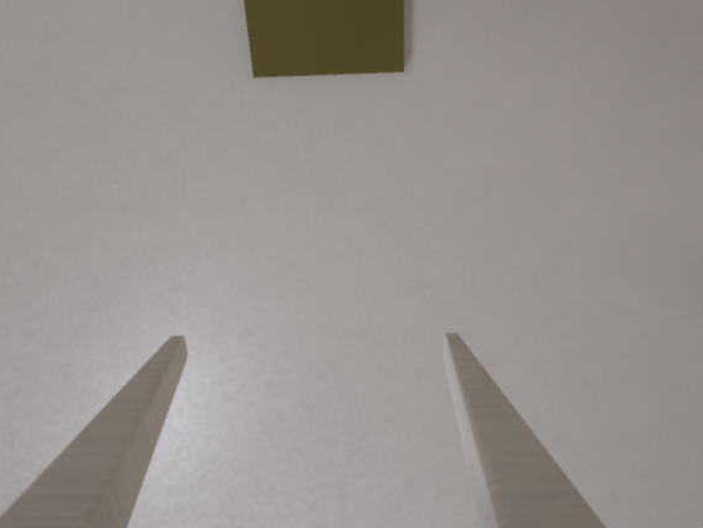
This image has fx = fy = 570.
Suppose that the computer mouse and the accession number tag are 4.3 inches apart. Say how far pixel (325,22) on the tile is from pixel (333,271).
Roughly 6.6 inches
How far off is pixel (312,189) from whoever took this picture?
Roughly 15.1 inches
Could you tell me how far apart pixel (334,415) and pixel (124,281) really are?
Roughly 8 inches
